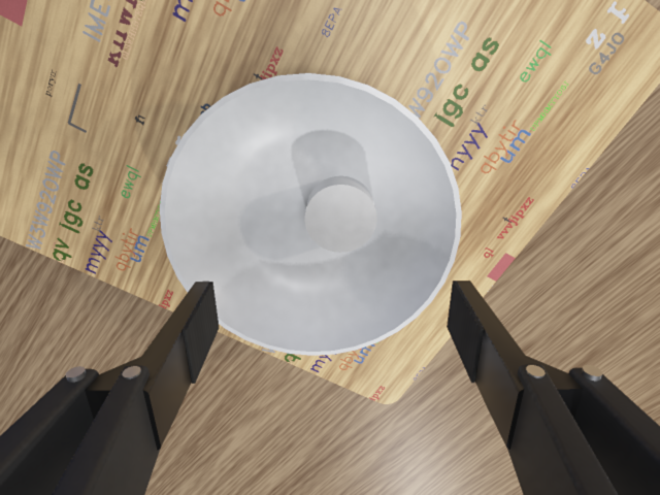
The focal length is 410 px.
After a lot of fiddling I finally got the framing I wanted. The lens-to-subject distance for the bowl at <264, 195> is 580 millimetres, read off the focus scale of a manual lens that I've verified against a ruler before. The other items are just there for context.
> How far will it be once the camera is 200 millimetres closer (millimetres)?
380 millimetres
